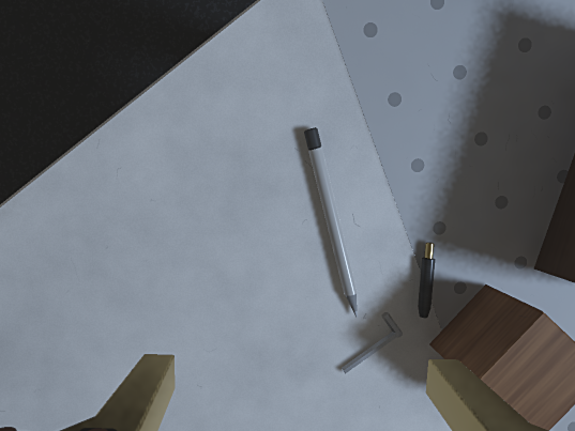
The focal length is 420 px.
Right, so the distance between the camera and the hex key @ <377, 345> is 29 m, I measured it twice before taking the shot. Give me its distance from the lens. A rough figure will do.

About 29 cm, going by the photo. Is 29 m a typo?

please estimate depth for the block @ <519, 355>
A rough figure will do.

25 cm

